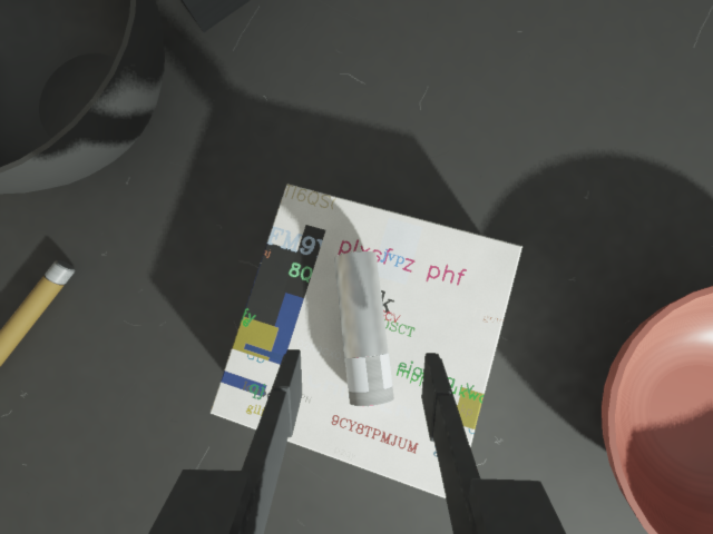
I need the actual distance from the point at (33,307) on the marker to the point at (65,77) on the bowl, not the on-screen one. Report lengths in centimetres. 16.9
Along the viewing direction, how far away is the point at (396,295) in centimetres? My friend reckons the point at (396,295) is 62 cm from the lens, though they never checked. 19.6
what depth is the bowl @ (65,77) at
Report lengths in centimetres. 28.2
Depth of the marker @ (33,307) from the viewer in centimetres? 25.1
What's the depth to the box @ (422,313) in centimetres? 19.3
